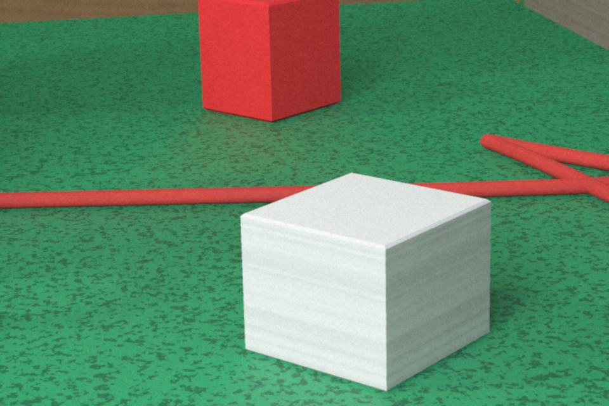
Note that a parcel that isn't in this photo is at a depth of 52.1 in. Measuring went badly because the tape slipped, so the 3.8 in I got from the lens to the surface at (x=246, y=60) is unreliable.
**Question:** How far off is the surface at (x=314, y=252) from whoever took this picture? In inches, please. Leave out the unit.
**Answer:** 13.6

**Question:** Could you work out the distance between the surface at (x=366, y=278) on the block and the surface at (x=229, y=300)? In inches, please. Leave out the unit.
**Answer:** 2.8

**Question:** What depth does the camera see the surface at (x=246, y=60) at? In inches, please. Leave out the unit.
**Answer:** 22.8

